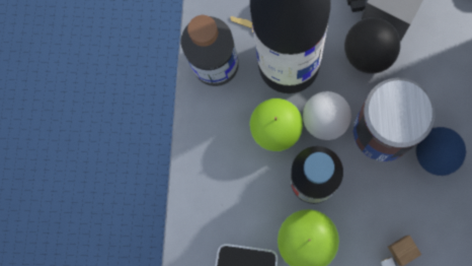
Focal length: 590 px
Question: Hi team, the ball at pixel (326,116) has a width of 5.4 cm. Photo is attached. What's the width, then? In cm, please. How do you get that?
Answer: Actual size ≈ 5.4 cm, as given
There's nothing to calculate: the width is 5.4 cm.
